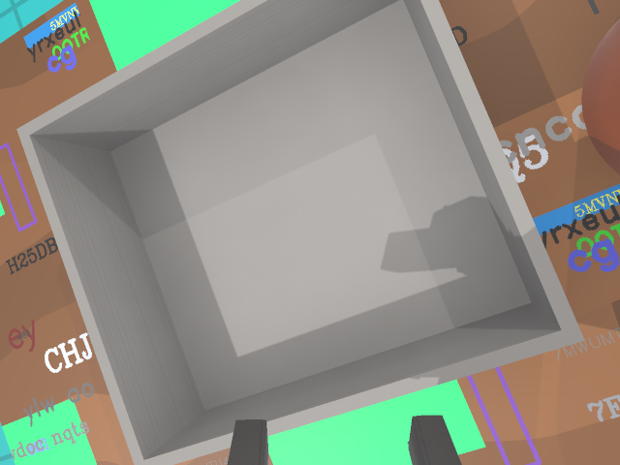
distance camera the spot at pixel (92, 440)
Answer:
Around 24.3 centimetres
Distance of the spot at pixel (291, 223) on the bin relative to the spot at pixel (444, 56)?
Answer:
Around 9.4 centimetres
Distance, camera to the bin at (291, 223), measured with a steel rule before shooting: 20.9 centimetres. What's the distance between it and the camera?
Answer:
20.9 centimetres
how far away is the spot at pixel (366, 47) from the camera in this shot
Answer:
Around 19.8 centimetres
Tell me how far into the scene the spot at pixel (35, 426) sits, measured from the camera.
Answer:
Around 25.2 centimetres
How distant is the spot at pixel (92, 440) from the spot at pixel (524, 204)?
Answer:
Around 23 centimetres
